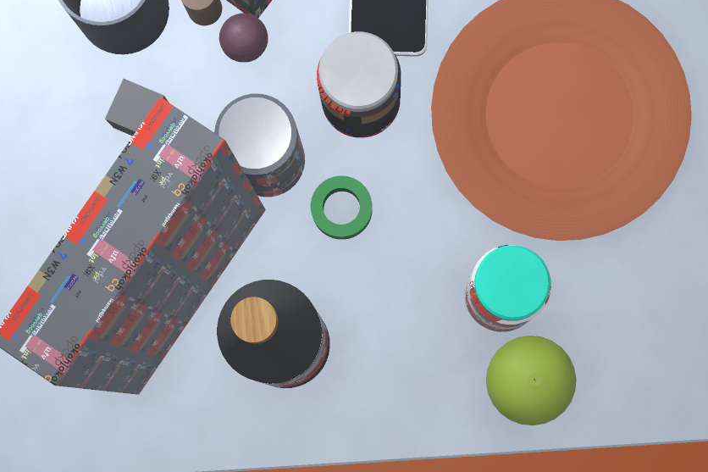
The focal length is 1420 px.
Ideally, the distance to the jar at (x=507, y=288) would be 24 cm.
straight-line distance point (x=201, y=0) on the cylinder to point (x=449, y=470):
89.6 cm
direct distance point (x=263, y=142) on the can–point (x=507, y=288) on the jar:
22.5 cm
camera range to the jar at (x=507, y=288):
111.5 cm
